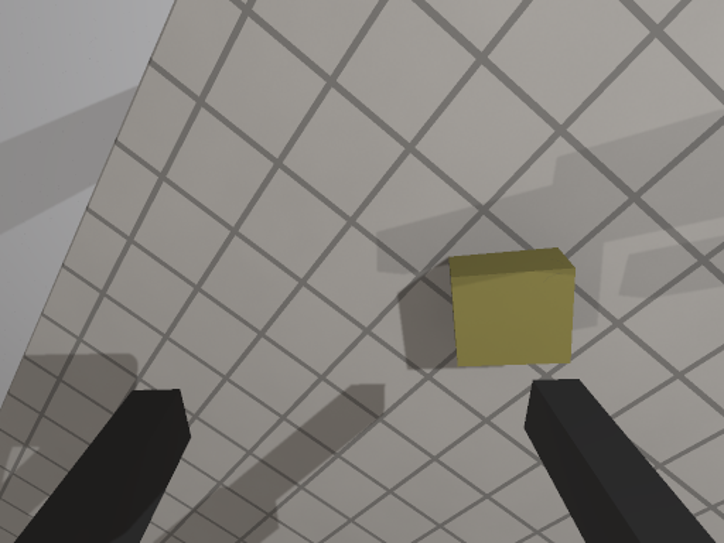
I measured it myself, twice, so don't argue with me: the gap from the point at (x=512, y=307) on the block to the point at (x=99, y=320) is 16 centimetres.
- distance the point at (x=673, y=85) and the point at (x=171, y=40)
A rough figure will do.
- I get 14 centimetres.
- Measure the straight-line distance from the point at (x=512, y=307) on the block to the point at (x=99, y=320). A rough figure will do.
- It's 16 centimetres, as stated.
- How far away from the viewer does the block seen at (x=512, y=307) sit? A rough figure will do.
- 12 centimetres.
